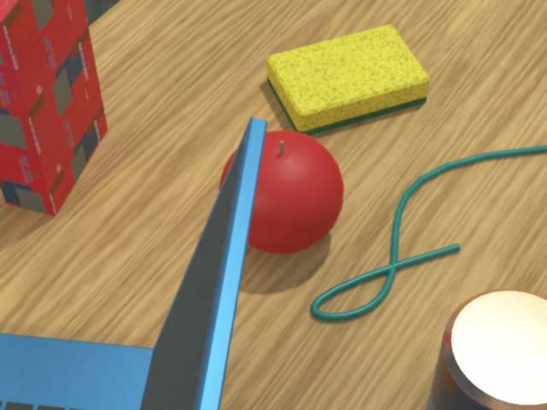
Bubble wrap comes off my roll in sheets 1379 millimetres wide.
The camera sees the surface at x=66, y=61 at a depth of 646 millimetres.
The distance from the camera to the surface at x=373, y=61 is 753 millimetres.
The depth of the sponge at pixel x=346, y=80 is 740 millimetres.
